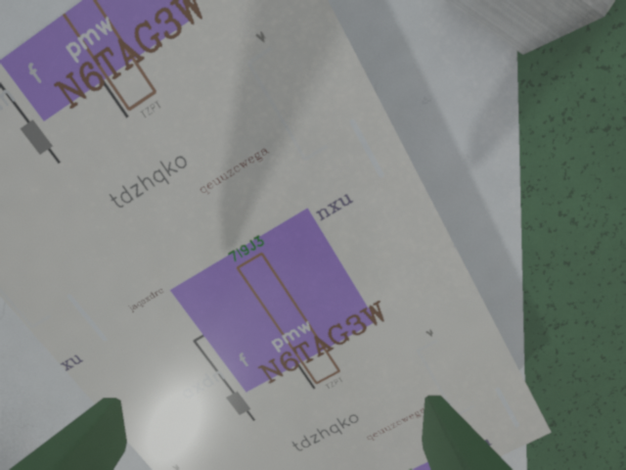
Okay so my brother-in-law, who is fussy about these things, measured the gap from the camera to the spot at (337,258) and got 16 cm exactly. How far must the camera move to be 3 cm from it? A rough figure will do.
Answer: 13 cm
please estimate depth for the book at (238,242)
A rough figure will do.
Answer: about 16 cm
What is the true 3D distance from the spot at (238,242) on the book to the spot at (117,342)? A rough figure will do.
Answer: about 8 cm
